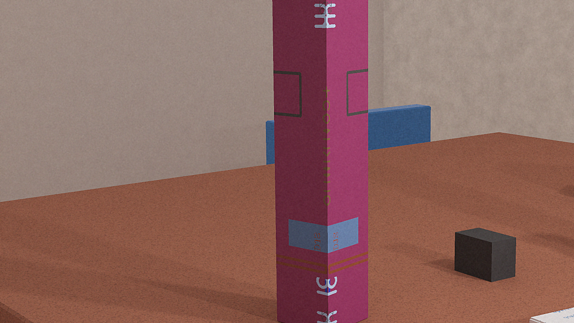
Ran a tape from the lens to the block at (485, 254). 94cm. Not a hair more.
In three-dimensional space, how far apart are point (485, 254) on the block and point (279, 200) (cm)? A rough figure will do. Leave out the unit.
22
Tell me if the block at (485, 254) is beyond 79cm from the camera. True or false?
true
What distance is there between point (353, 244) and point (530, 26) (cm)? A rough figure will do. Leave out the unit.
454
